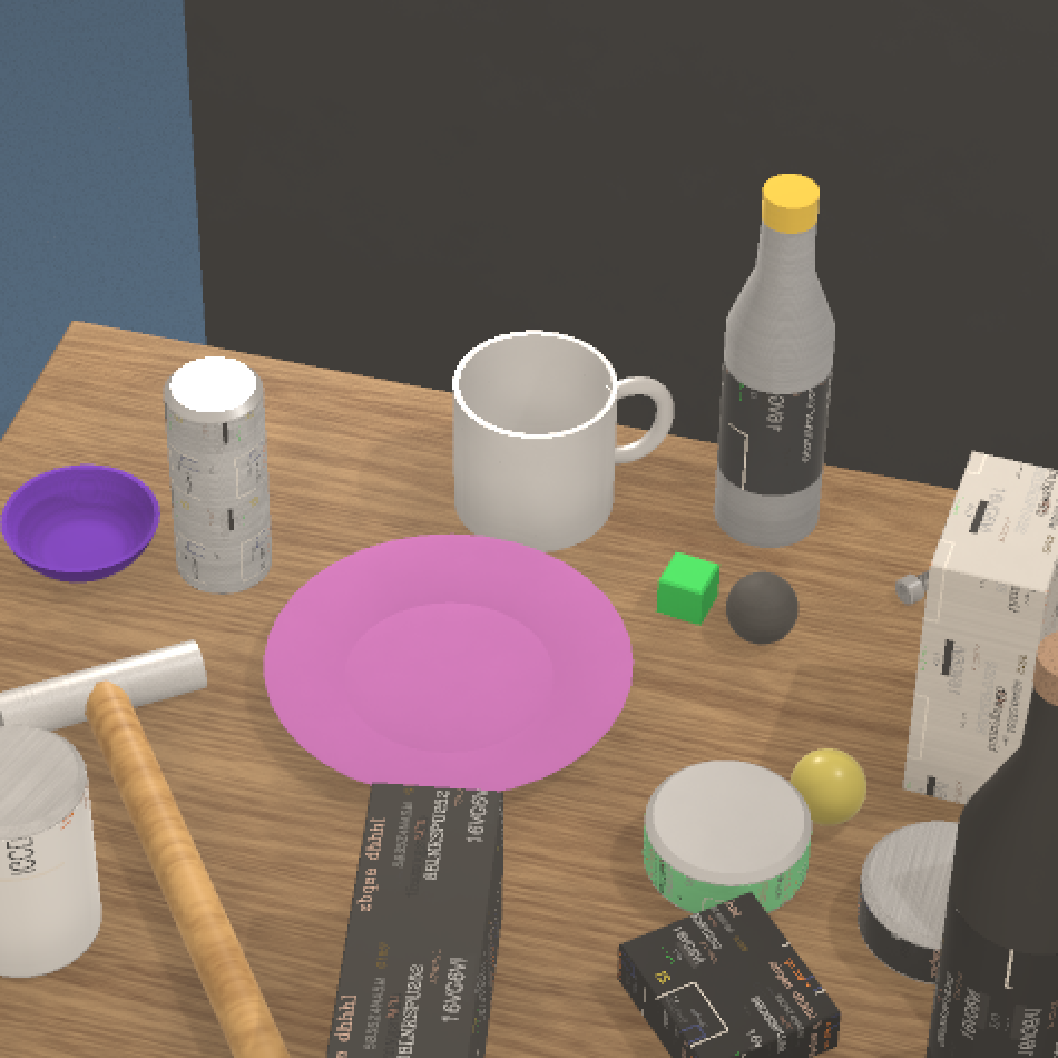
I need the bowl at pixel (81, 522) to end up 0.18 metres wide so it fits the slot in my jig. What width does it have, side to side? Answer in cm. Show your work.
Depth ≈ 192.0 cm
Edges: (1, 523), (157, 523)
Span in pixels = 157 - 1 = 156 px
Focal length ≈ 3440 px
Physical span = depth · span in pixels / focal length = 192.0 · 156 / 3440 = 8.7 cm
